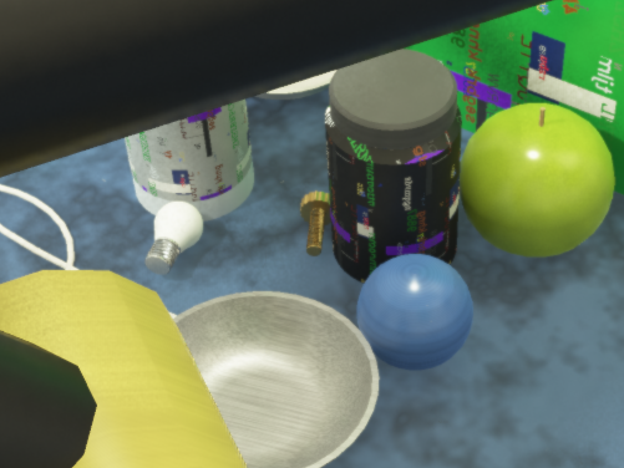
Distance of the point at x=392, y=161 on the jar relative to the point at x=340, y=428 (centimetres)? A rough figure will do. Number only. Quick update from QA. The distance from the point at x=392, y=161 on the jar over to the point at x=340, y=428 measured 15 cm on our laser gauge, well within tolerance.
15
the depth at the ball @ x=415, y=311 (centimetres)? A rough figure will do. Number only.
72
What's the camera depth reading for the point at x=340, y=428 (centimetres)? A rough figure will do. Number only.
73
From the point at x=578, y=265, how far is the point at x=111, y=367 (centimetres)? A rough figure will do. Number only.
46
